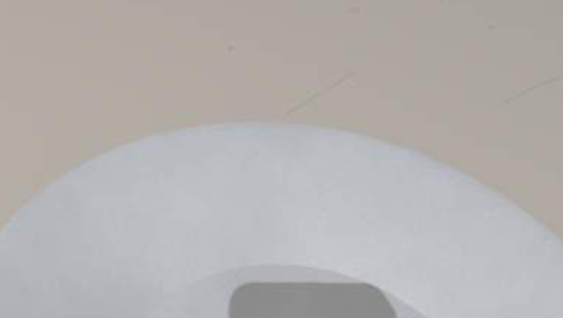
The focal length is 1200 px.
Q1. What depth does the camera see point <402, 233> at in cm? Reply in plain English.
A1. Maybe 28.3 cm.

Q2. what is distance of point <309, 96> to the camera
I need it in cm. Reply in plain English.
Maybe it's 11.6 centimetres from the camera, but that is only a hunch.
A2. It's roughly 32.7 cm from the lens.

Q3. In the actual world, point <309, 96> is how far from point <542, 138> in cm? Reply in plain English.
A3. It's about 6.5 cm.

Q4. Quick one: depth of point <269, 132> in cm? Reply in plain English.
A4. It's about 28.8 cm away.

